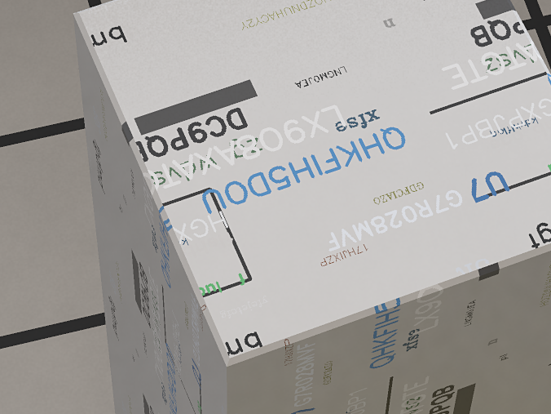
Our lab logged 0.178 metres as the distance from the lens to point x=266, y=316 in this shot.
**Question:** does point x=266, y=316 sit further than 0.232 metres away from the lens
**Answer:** no

